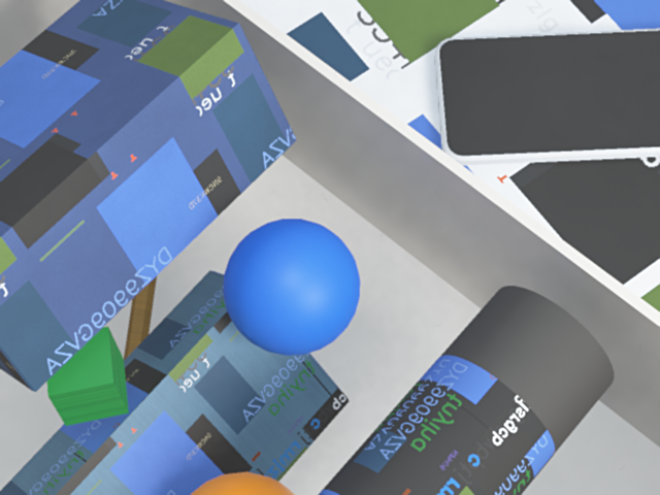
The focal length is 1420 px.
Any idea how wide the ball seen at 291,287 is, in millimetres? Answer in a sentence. The width of the ball seen at 291,287 is 55 mm.
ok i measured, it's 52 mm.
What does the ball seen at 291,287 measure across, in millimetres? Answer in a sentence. The physical width of the ball seen at 291,287 comes out to 52 mm.
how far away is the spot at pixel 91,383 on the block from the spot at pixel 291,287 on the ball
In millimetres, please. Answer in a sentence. The 3D distance between the spot at pixel 291,287 on the ball and the spot at pixel 91,383 on the block comes to 85 mm.
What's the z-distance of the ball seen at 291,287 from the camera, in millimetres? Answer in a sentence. The distance from the camera to the ball seen at 291,287 is 531 mm.
